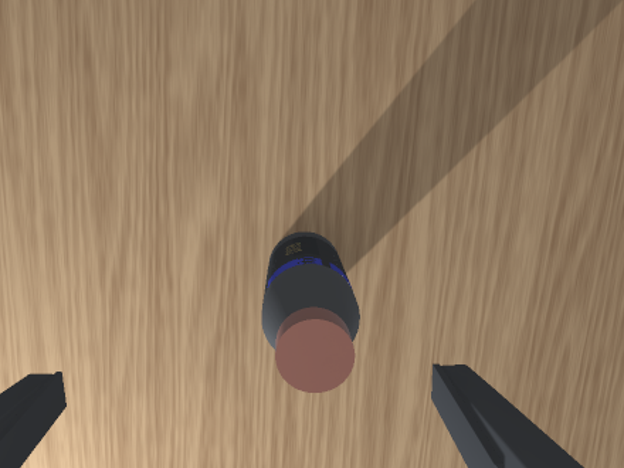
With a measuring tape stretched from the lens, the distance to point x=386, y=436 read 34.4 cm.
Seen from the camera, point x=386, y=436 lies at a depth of 34.4 cm.
